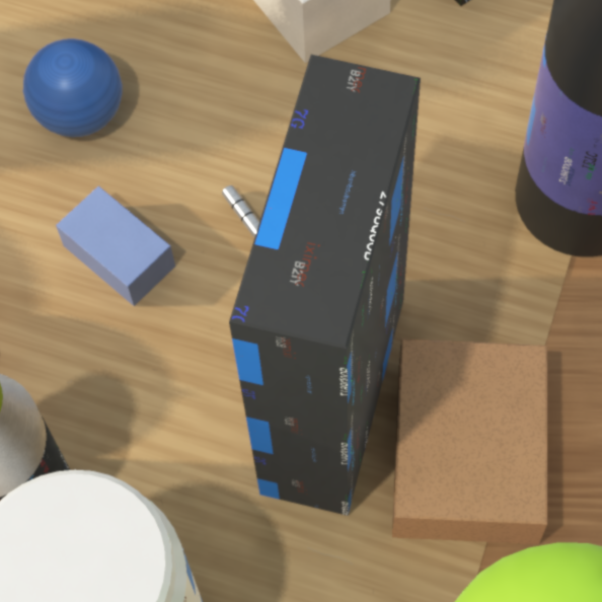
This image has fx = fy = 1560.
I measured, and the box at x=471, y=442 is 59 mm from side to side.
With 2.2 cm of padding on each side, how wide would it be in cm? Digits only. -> 10.3
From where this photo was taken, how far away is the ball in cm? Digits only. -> 66.3
